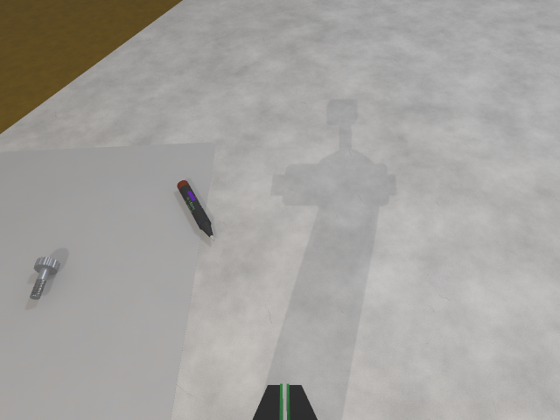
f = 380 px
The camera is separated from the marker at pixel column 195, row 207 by 47.1 centimetres.
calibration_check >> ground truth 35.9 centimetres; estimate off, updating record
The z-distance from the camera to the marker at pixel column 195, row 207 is 35.9 centimetres.
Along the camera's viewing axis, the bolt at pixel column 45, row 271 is 32.3 centimetres out.
